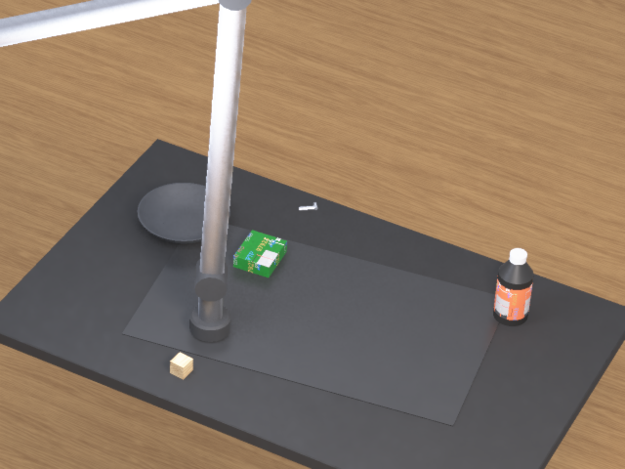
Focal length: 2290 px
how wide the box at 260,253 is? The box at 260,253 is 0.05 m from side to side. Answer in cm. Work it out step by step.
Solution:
Real size = 5.0 cm (from the question)
No estimate is needed, so the answer is 5.0 cm.
